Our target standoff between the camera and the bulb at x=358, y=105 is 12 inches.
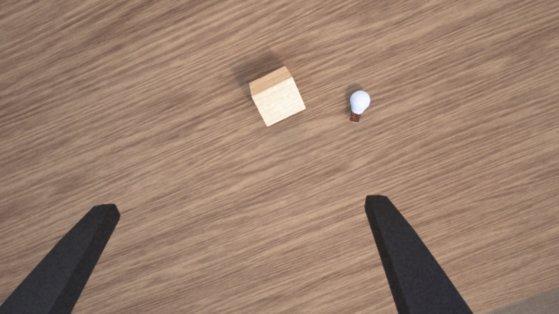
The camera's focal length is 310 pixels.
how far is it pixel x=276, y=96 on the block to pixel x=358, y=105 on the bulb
That's roughly 4 inches.

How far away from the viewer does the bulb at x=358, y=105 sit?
It's about 13.8 inches away.

